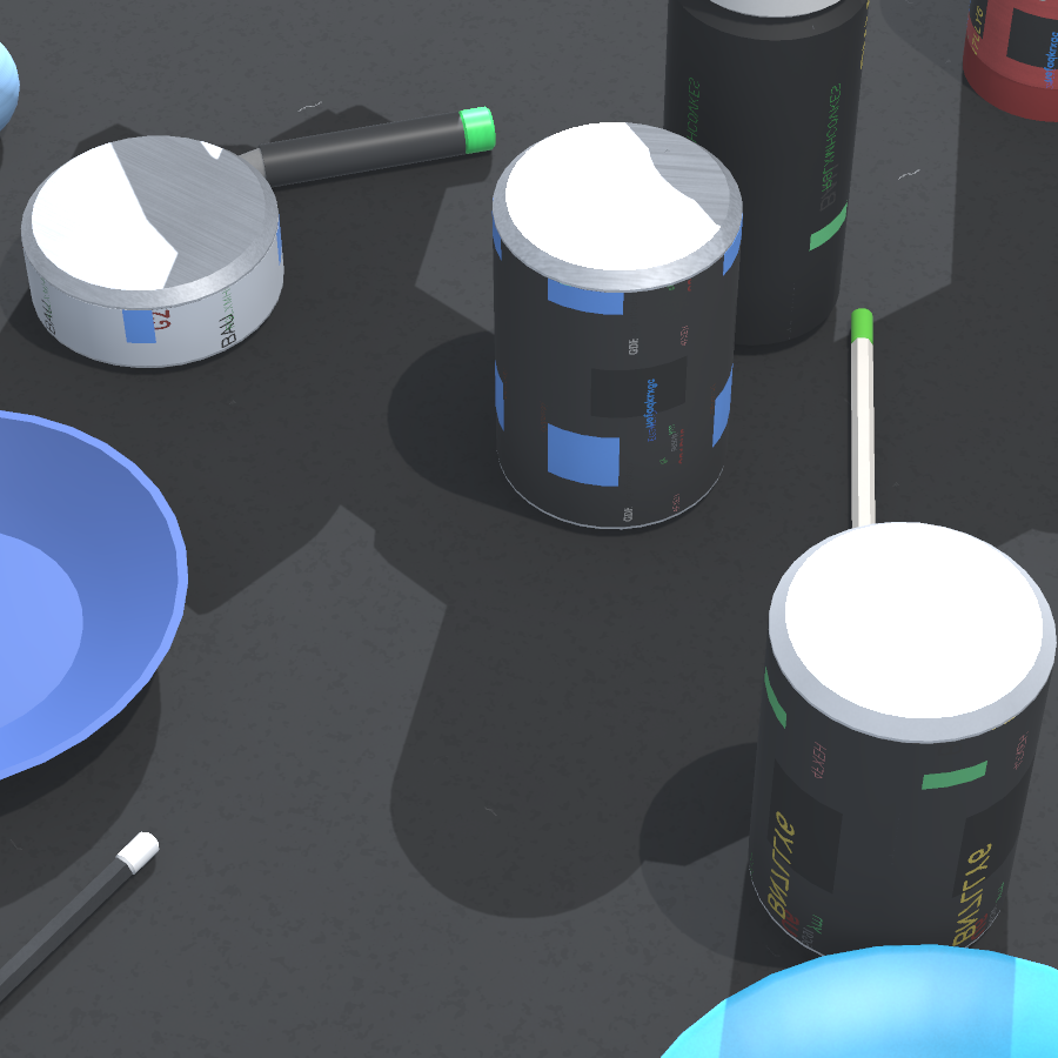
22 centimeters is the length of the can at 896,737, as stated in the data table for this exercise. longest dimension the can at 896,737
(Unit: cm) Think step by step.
Real span ~ 22.0 cm, as given
So the length is 22.0 cm.
